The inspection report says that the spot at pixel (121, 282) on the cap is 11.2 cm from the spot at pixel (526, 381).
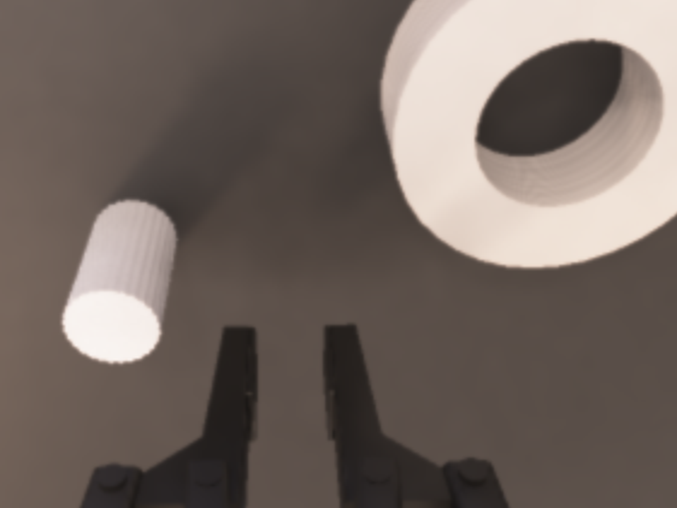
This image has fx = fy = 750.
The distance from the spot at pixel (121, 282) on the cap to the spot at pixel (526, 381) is 11.2 cm.
